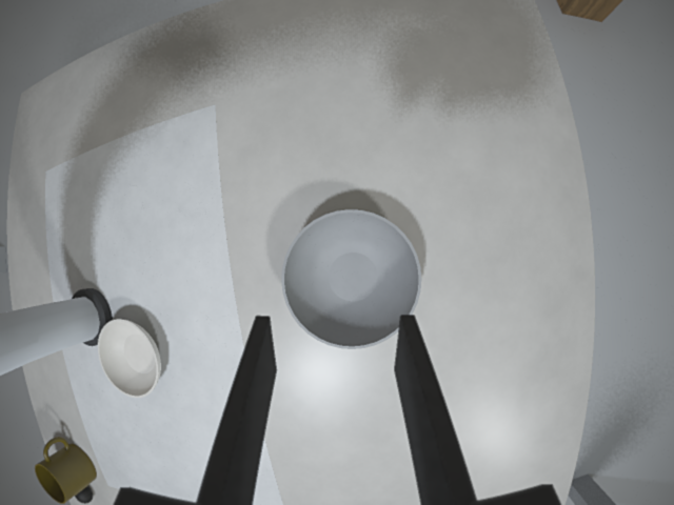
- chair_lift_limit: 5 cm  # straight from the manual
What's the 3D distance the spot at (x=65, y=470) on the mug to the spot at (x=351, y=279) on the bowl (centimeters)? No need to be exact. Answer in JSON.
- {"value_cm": 61}
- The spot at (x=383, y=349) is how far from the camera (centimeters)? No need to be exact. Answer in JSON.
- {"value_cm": 39}
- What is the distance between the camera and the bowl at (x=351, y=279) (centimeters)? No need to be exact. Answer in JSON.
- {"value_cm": 39}
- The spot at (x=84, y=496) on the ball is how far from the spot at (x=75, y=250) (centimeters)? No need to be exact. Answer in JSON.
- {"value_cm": 49}
